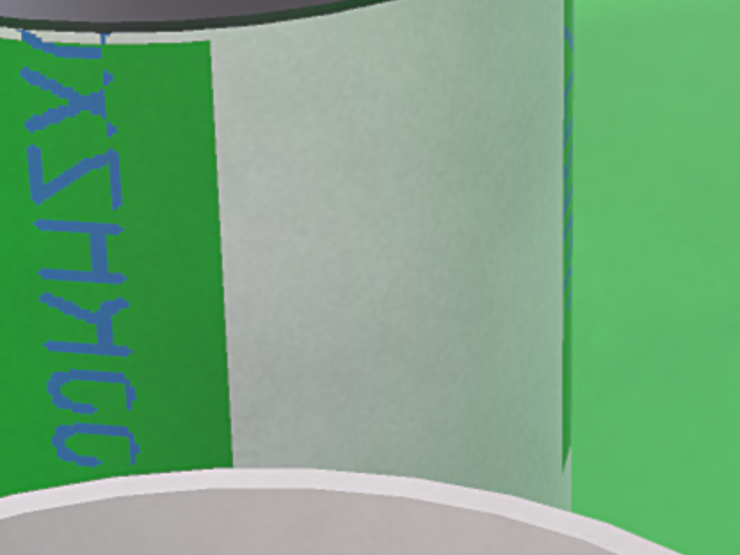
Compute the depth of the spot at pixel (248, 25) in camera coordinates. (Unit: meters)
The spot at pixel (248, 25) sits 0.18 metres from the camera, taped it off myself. 0.18 metres from the camera.
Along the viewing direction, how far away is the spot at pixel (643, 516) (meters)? 0.28 metres from the camera.
